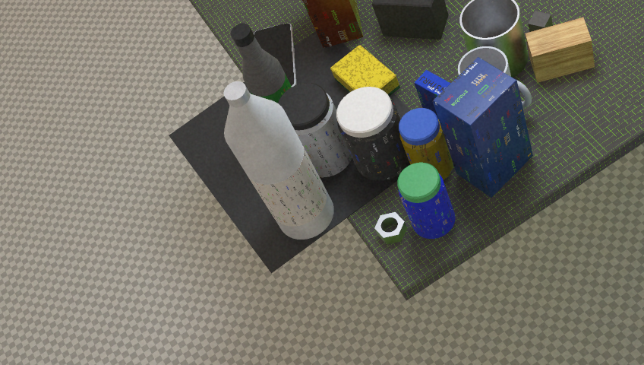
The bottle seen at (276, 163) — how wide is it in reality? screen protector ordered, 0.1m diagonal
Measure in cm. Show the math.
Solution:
Depth ≈ 142.9 cm
Opposite edges: (248, 175), (300, 142)
Size in pixels = √((300 − 248)² + (175 − 142)²) = 62 px
Focal length ≈ 1050 px
True size = depth × size in pixels ÷ focal length = 142.9 × 62 ÷ 1050 = 8.4 cm
